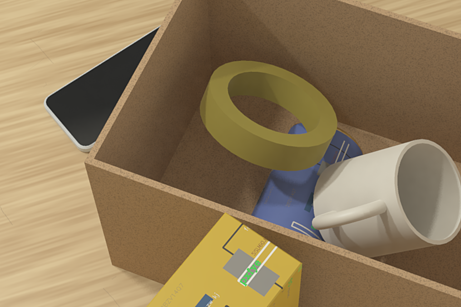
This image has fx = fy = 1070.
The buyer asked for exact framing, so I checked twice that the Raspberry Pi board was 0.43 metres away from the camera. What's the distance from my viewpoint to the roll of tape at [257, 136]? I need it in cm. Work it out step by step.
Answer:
Real span ≈ 10.2 cm
Opposite edges: (207, 85), (328, 146)
Span in pixels = √((328 − 207)² + (146 − 85)²) = 136 px
Depth = focal length × real span / span in pixels = 1070 × 10.2 / 136 = 80.2 cm
